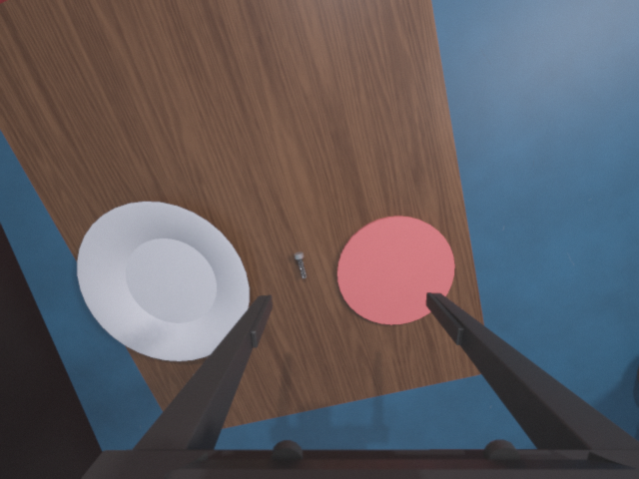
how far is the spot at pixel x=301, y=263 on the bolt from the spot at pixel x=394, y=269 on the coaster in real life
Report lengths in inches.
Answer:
3 inches
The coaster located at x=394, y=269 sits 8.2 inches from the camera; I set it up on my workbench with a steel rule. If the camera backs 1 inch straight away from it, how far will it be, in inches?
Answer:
9.2 inches
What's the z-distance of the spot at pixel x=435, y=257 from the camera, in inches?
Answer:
8 inches
